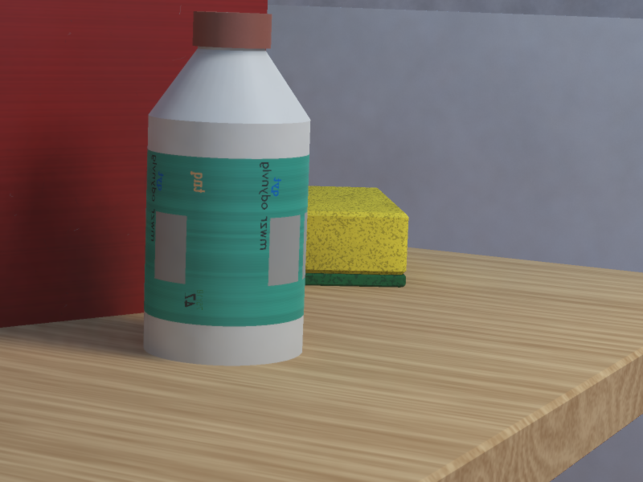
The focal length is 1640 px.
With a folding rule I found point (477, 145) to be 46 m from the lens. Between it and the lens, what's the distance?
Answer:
I think there's been a mix-up: it looks like 46 in, not 46 m.
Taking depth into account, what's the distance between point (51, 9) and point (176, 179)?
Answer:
about 4.1 in
